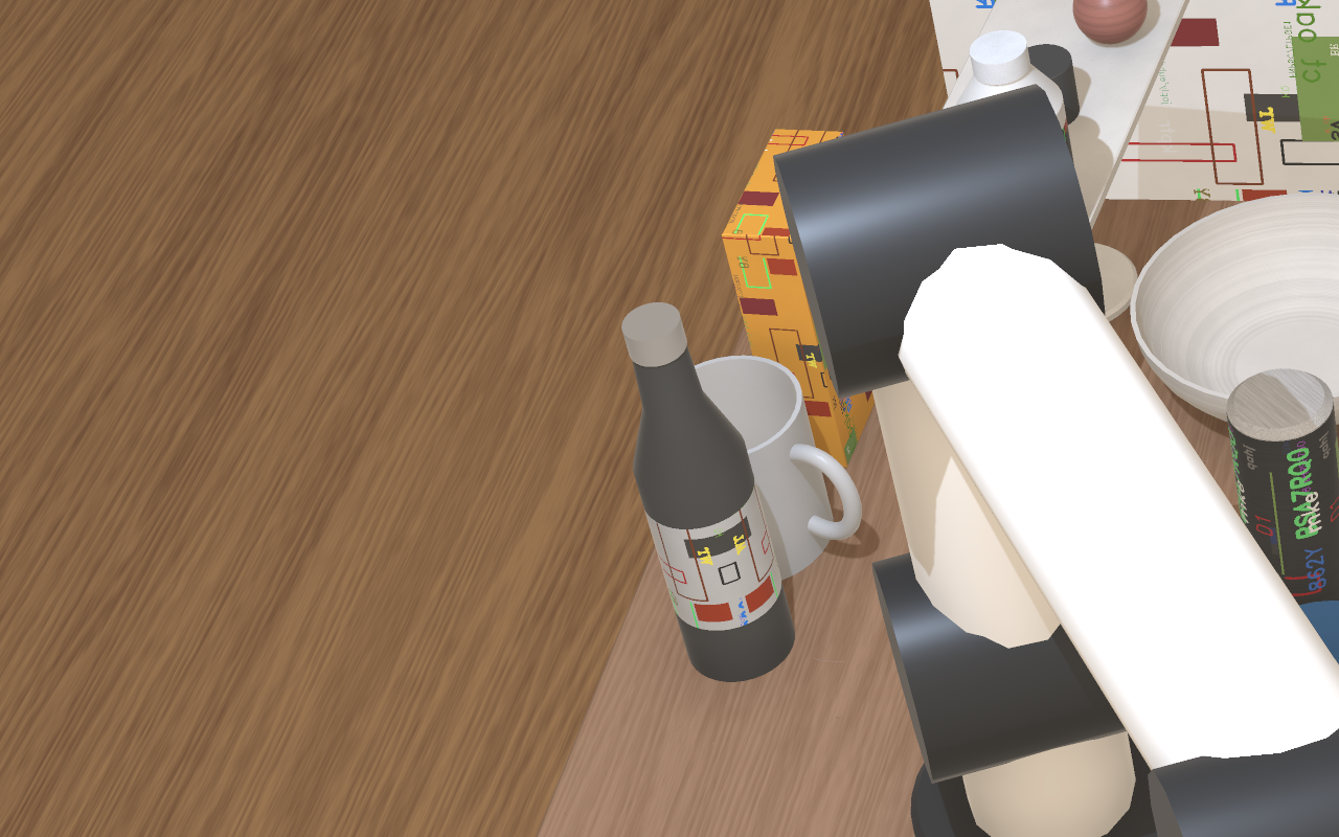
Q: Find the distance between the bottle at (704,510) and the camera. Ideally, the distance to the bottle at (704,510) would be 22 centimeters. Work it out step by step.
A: Actual size: about 5.9 cm
Opposite edges: (643, 506), (753, 476)
Apparent size = sqrt((753 - 643)^2 + (506 - 476)^2) = 114 px
Focal length: about 3210 px
Distance = focal length * actual size / apparent size = 3210 * 5.9 / 114 = 166.1 cm
